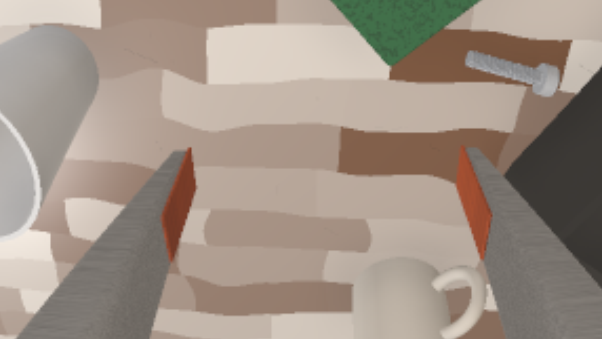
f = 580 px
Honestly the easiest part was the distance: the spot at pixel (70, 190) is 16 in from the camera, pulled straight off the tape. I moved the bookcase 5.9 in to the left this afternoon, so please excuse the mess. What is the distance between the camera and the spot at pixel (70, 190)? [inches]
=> 16 in.
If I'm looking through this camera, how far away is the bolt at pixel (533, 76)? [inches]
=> 12.7 in.
